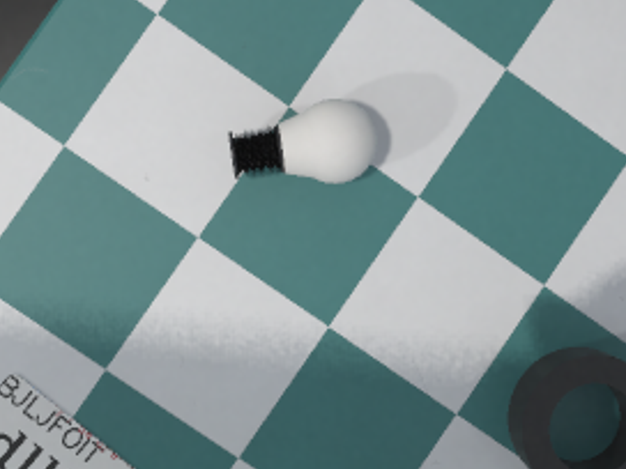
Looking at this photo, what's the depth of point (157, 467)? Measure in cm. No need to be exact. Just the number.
37

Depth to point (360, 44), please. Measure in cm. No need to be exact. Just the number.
37

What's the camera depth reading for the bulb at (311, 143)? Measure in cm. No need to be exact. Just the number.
35

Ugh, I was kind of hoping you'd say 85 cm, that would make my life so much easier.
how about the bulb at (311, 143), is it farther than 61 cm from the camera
Nope.

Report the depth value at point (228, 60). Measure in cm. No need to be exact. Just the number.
37

